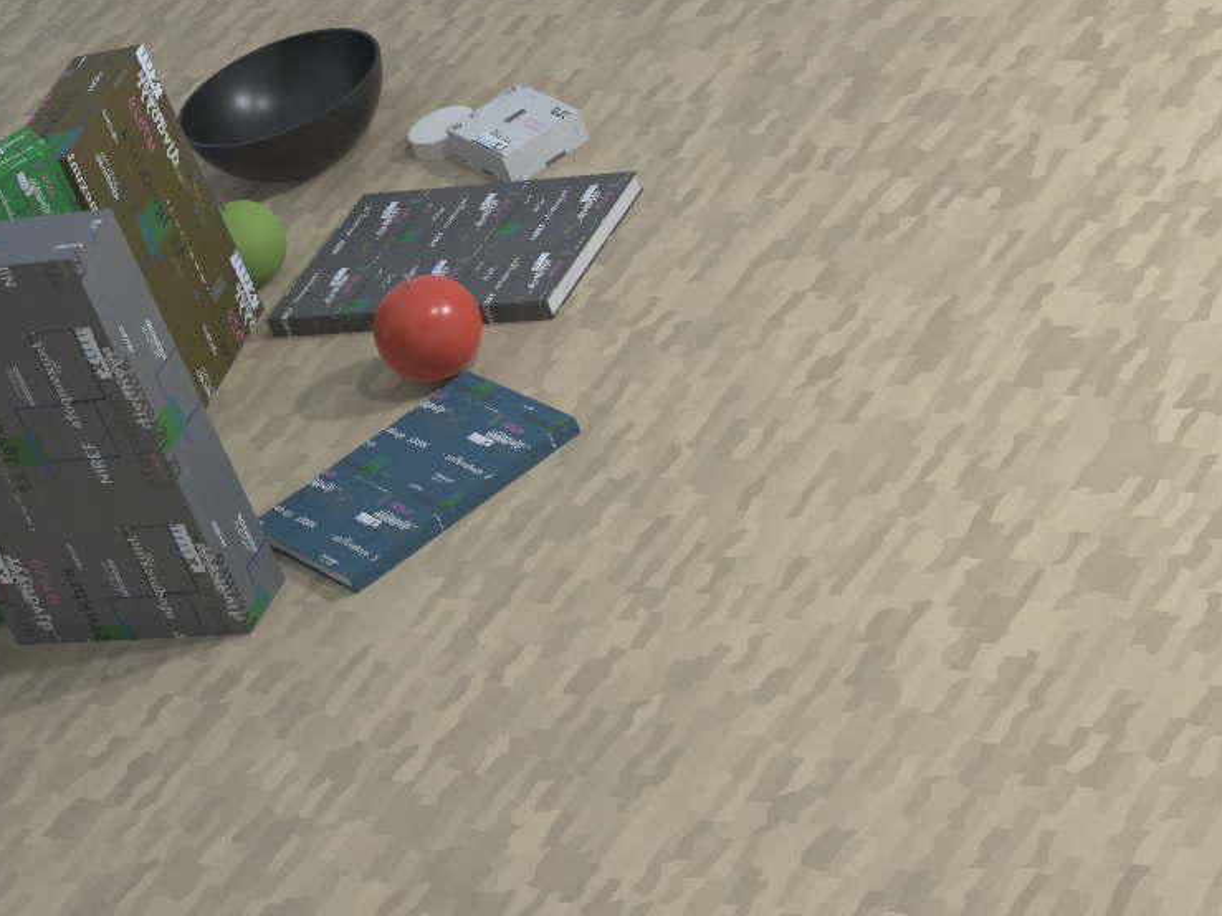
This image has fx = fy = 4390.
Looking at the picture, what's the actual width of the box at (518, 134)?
~0.08 m
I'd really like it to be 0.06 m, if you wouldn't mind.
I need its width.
~0.08 m
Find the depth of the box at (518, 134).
~3.16 m
